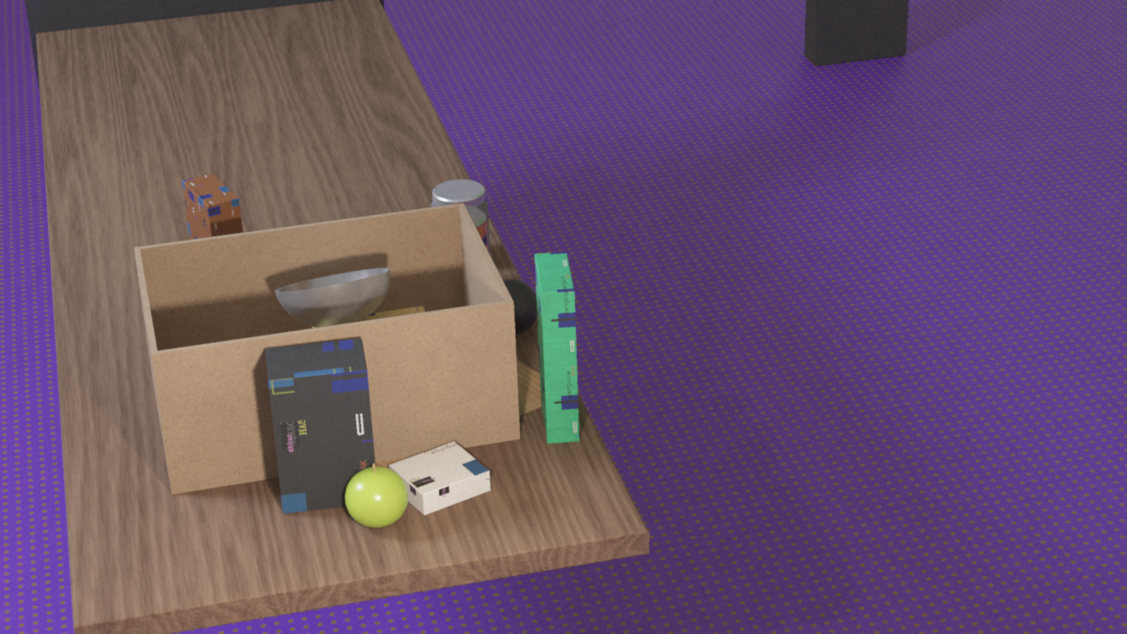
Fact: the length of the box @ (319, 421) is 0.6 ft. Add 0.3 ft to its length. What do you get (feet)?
0.9 ft
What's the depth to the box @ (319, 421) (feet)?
7.3 ft
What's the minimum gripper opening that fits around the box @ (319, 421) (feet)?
0.3 ft
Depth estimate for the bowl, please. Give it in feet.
7.9 ft
